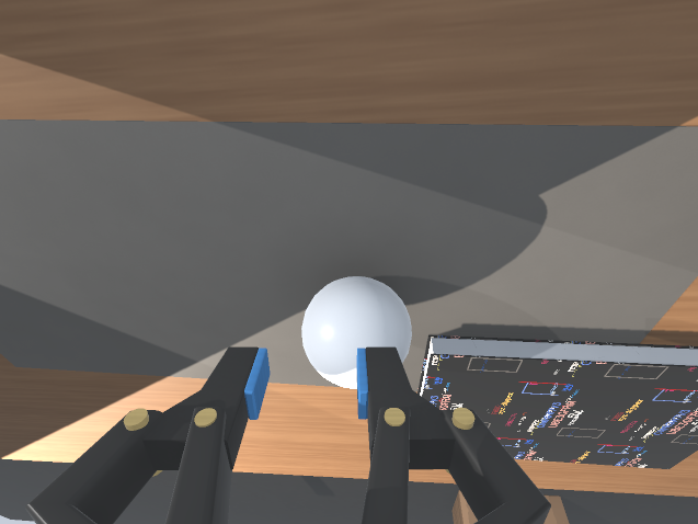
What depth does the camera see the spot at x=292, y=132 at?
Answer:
The camera is 14.5 cm from the spot at x=292, y=132.
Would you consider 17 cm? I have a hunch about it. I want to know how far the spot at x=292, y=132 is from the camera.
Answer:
14.5 cm from the camera.
